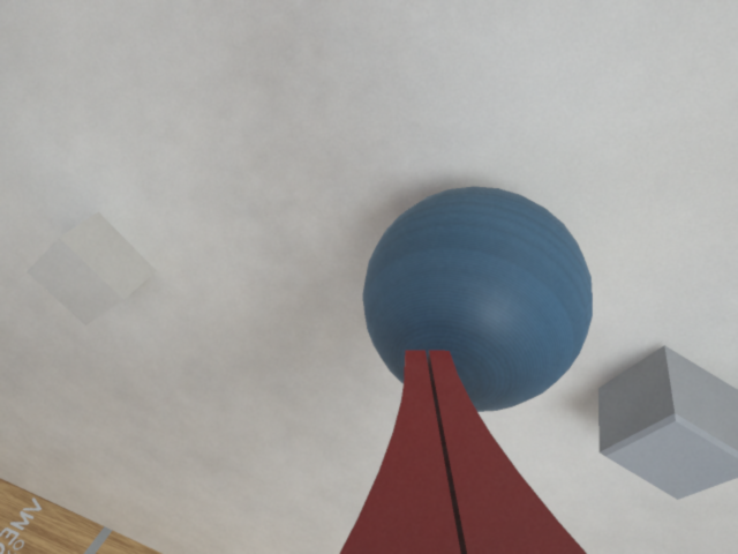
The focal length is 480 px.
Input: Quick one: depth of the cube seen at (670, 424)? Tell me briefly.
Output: Its depth is about 5.9 in.
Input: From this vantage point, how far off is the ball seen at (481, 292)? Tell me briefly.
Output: Estimated at 4.5 in.
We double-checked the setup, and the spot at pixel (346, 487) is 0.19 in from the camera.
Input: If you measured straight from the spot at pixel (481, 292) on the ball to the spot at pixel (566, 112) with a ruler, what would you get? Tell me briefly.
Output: Roughly 2.5 in.
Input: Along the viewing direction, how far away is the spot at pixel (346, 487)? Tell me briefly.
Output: That 0.19 in doesn't fit this picture. I'd estimate 12.8 in.
